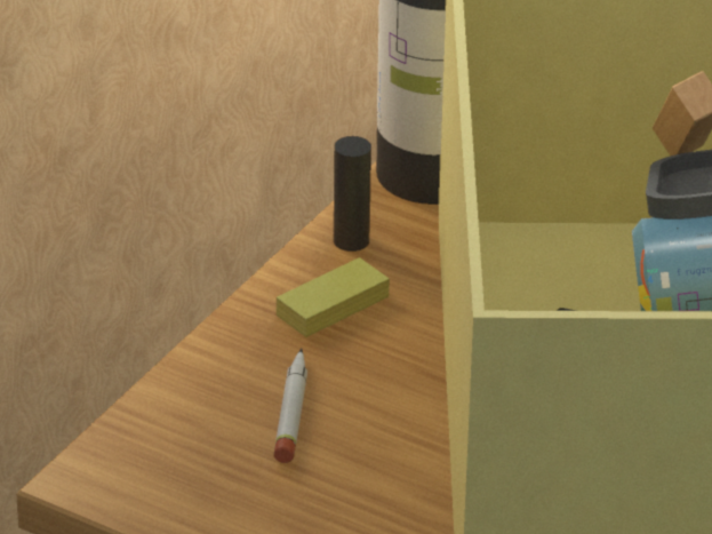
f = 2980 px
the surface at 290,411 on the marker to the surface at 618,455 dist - 0.9 ft.
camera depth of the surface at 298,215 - 8.8 ft.
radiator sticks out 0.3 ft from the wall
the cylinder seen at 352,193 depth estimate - 6.3 ft.
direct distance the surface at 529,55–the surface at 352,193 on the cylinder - 0.5 ft.
